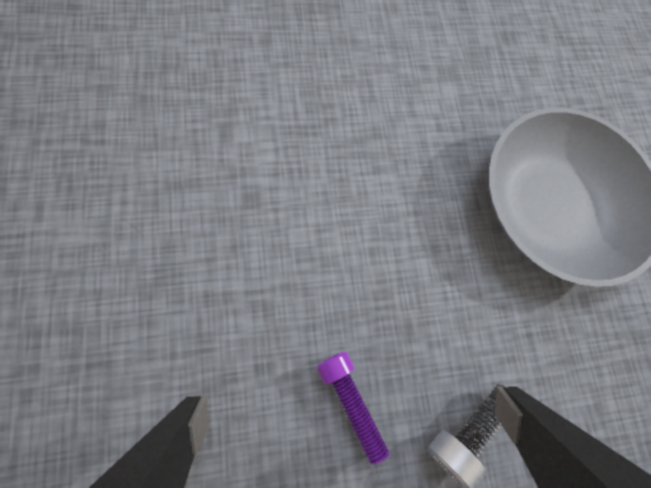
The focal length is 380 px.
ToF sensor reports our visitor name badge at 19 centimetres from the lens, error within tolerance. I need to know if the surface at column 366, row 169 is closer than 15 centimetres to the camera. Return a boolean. False
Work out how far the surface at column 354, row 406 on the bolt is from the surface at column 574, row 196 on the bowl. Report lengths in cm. 16.9 centimetres.
